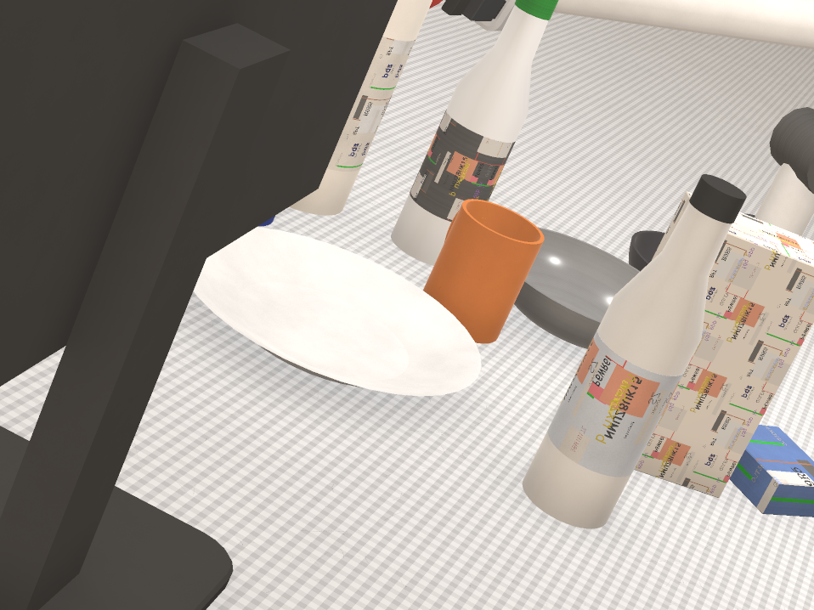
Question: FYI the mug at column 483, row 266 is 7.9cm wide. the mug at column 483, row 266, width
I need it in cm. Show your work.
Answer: Actual span: about 7.9 cm, as given
There's nothing to calculate: the width is 7.9 cm.
